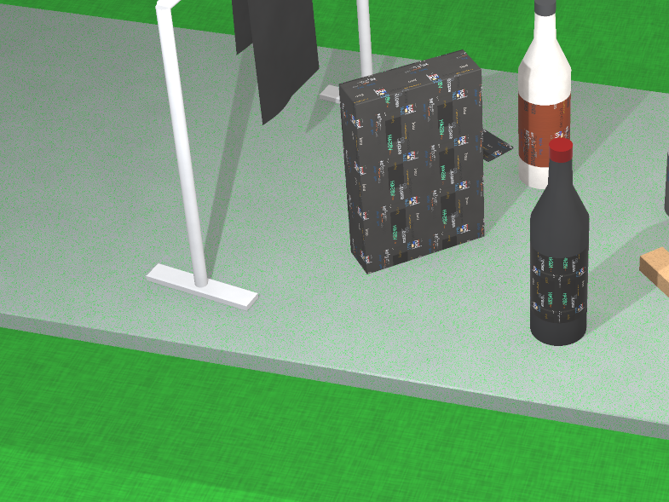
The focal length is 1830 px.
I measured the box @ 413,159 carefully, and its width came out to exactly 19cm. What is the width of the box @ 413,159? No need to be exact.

19cm

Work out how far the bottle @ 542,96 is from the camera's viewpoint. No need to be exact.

255cm

